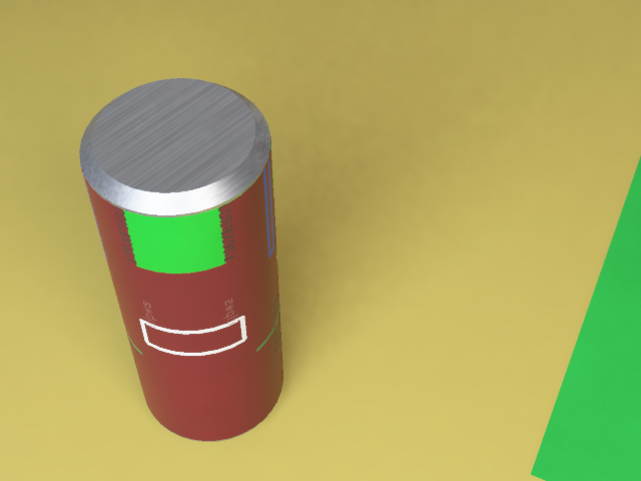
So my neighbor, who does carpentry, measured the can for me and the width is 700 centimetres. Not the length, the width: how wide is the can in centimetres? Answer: Roughly 5.1 centimetres. The 700 centimetres figure must have the wrong number or unit.
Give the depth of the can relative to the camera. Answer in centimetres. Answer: Roughly 26.2 centimetres.
